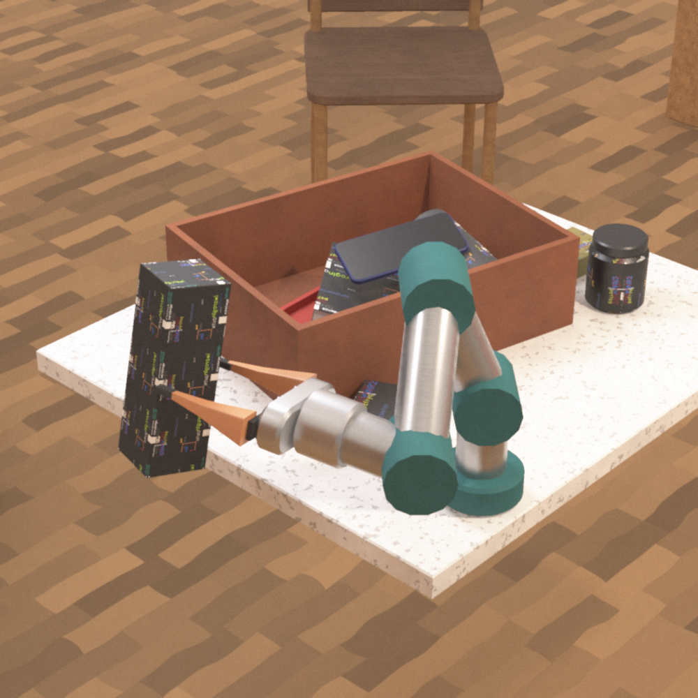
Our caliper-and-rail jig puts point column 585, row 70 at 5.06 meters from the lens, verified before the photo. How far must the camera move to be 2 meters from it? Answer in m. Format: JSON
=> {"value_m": 3.06}
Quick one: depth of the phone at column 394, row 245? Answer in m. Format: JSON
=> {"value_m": 2.03}
